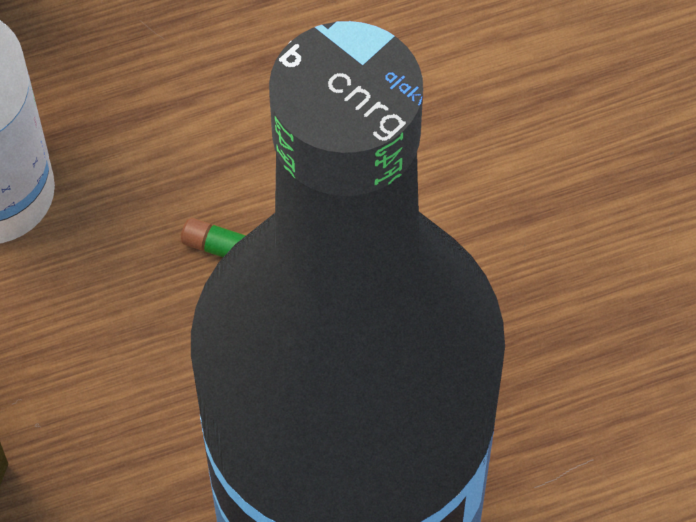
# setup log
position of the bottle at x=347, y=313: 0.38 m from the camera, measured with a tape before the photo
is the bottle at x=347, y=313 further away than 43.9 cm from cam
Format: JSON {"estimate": false}
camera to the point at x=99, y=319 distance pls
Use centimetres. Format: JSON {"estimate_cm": 59}
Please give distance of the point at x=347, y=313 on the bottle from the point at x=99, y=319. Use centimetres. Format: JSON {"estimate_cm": 22}
